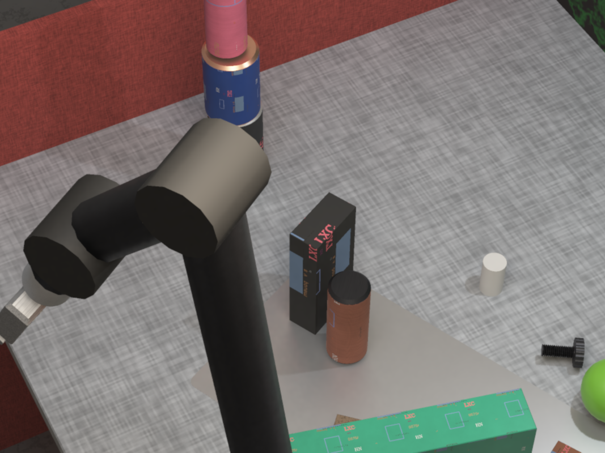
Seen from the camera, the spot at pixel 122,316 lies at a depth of 6.8 feet.
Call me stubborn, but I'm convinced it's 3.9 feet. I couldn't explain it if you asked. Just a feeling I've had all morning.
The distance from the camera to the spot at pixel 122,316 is 6.8 feet.
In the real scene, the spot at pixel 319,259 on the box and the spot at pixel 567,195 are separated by 1.5 feet, point to point.
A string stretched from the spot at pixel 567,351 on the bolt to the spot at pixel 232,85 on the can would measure 1.8 feet.
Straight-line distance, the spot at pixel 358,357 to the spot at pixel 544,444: 0.8 feet.
